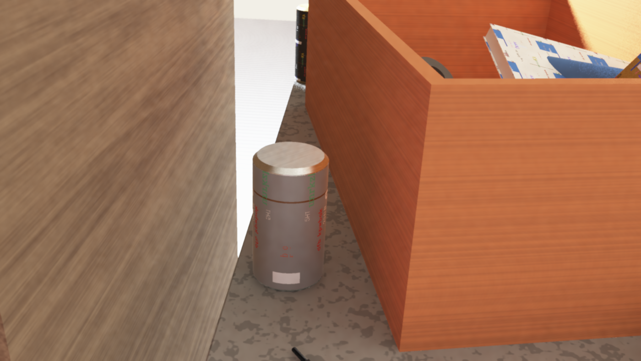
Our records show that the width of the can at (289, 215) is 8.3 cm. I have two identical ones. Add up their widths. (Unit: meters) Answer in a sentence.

It works out to 0.166 m.

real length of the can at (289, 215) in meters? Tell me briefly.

0.173 m end to end.

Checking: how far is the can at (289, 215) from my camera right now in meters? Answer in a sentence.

It's 0.7 m away.

